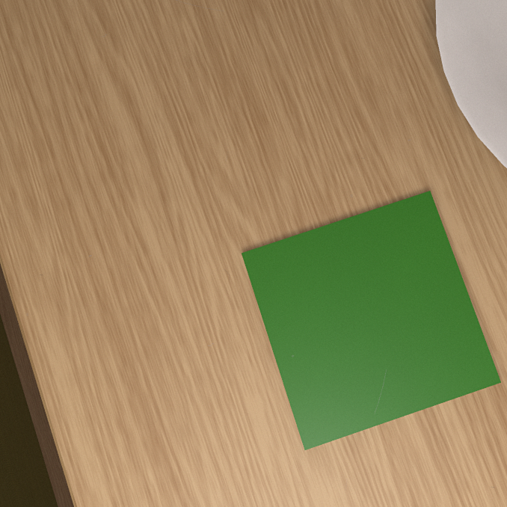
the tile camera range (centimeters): 32
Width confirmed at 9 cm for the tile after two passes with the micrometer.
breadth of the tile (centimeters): 9
